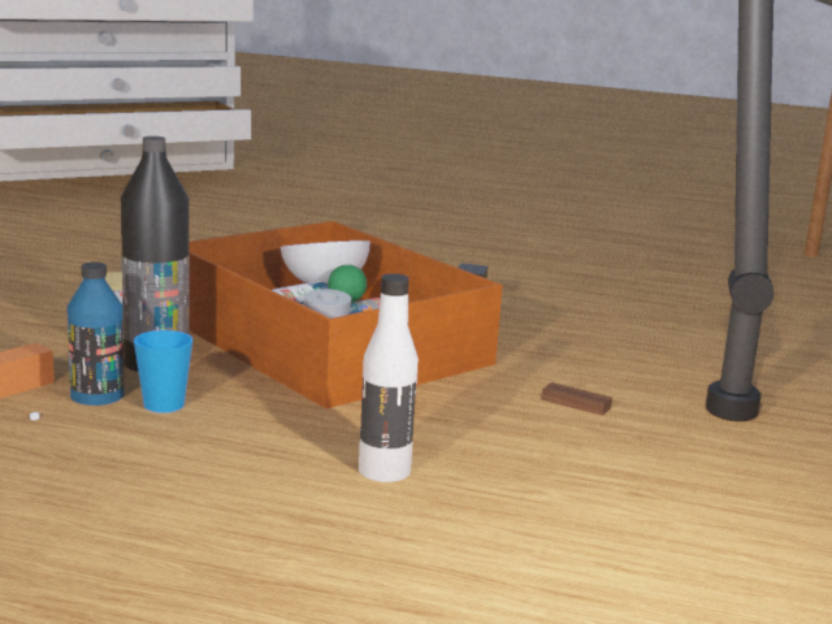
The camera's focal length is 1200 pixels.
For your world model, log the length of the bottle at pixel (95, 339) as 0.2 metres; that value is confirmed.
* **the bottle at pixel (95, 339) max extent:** 0.2 metres
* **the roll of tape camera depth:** 1.9 metres
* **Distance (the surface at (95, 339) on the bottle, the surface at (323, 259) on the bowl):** 0.5 metres
